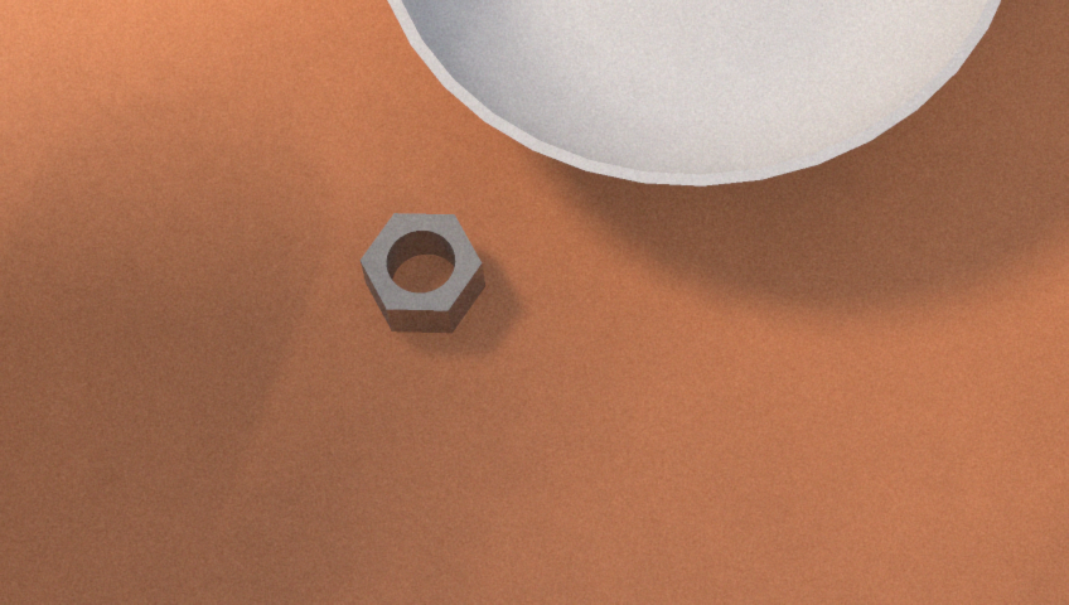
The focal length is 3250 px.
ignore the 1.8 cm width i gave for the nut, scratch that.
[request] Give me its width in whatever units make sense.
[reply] About 2.9 cm
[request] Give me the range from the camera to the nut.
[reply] About 79.5 cm
